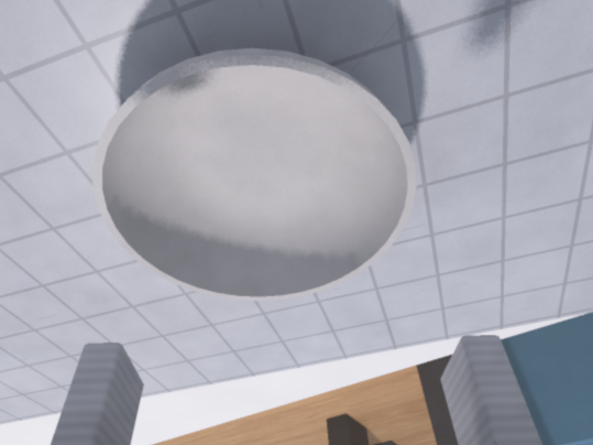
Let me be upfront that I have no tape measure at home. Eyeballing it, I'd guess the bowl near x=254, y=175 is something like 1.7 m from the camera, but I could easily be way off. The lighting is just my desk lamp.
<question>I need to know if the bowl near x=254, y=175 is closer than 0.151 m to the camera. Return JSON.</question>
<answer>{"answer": false}</answer>
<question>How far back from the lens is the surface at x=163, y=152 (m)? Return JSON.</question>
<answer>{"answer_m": 0.171}</answer>
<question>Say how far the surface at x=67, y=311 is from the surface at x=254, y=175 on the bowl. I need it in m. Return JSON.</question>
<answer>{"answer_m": 0.151}</answer>
